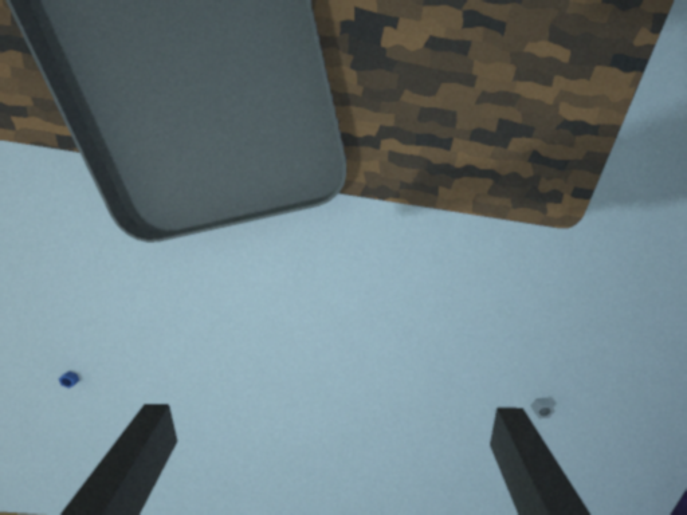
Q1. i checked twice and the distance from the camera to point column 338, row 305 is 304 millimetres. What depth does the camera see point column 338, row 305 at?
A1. 304 millimetres

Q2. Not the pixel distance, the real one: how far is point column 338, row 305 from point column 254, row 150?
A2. 135 millimetres

